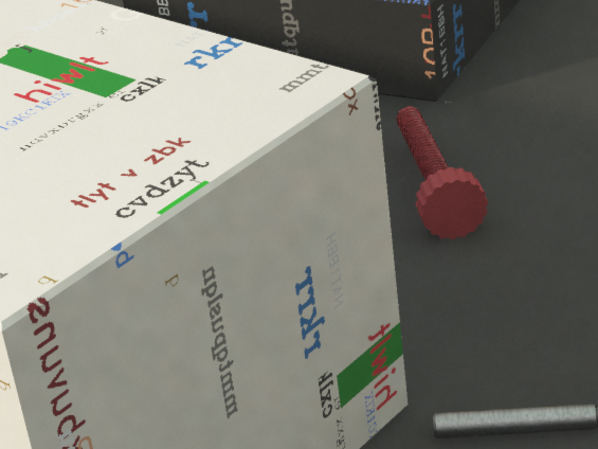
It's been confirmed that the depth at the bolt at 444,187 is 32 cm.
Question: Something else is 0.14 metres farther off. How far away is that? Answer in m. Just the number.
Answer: 0.46

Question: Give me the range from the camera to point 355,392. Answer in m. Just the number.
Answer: 0.268

